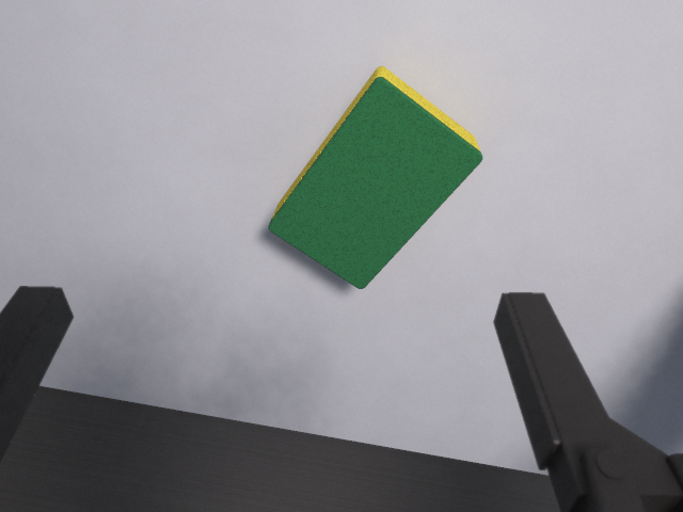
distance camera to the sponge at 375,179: 0.313 meters
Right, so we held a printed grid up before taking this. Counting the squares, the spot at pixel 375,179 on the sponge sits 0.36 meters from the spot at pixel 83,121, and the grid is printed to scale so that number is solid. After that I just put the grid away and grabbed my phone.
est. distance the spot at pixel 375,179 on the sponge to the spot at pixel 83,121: 0.36 meters
